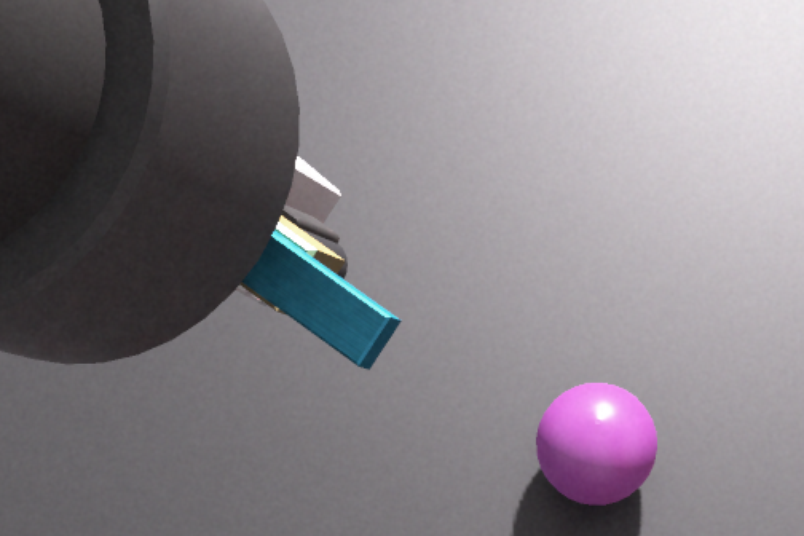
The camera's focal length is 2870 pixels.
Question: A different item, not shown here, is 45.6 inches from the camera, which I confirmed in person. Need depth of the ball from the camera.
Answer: 25.8 inches.

